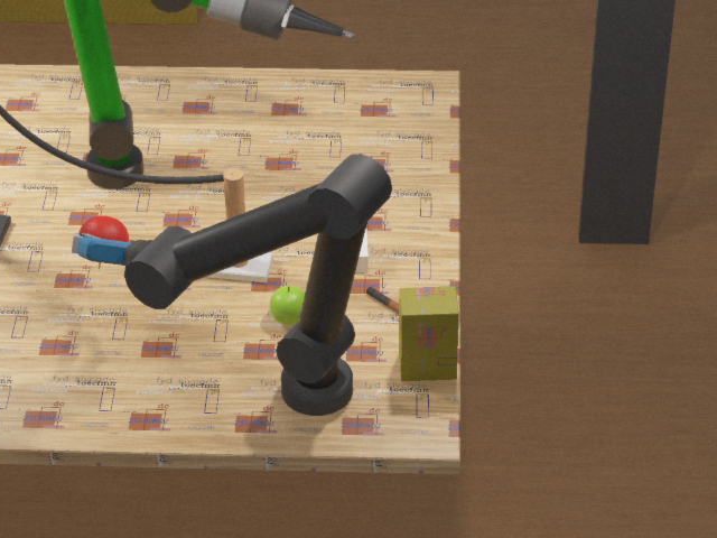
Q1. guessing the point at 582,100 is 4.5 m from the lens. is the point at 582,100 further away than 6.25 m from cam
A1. No.

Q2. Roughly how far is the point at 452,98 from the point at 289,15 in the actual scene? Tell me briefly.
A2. Somewhere around 0.43 m.

